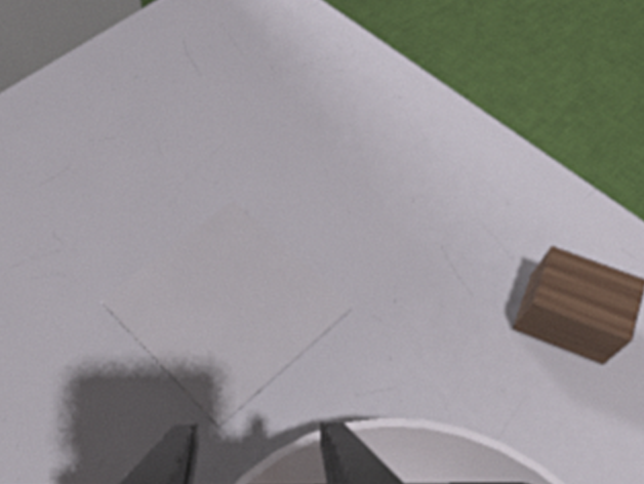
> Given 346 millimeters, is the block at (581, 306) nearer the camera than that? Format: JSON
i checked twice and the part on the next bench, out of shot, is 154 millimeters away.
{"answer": true}
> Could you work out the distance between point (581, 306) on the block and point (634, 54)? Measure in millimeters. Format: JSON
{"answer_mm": 1405}
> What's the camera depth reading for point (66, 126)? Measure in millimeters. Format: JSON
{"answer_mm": 360}
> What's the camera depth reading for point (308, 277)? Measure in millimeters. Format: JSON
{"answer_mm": 313}
